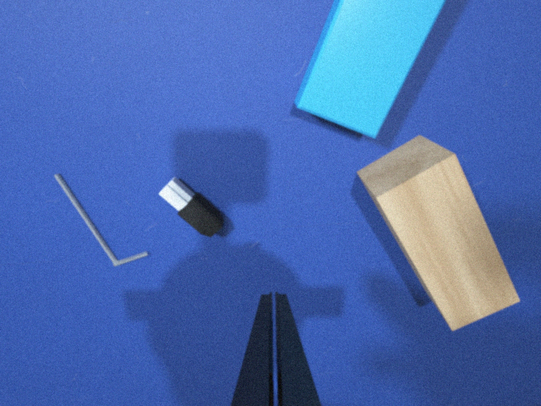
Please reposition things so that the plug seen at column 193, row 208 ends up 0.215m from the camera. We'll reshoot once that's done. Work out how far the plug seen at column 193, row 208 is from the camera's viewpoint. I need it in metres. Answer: Estimated at 0.19m.
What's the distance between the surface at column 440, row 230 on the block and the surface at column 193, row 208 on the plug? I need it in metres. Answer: Roughly 0.132m.
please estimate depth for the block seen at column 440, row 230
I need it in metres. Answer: I'd estimate 0.168m.
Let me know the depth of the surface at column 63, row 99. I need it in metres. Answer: It's 0.178m away.
